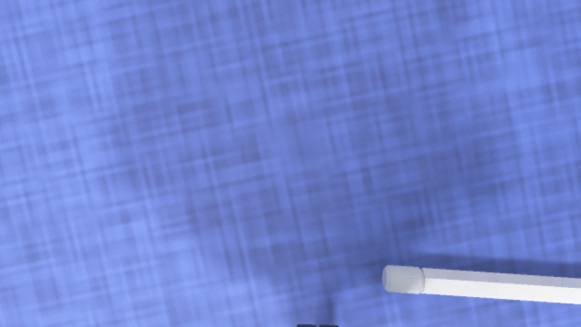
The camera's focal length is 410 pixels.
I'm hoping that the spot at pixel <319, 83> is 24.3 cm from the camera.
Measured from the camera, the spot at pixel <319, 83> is 11.8 cm away.
